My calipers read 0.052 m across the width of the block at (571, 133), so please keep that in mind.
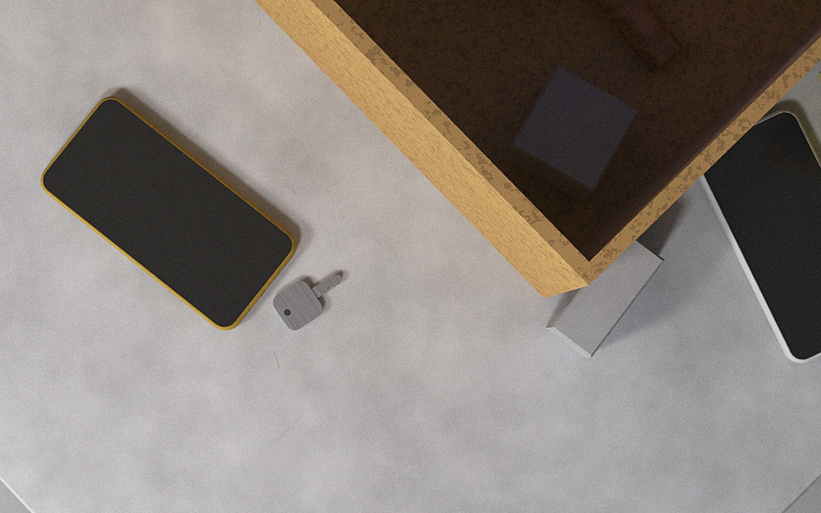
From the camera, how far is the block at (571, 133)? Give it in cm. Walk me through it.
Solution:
Actual size = 5.2 cm (from the question)
Endpoints: (531, 110), (612, 157)
Size in the image = sqrt((612 - 531)**2 + (157 - 110)**2) = 94 px
Focal length ~ 1370 px
Distance = focal length * actual size / size in the image = 1370 * 5.2 / 94 = 75.8 cm
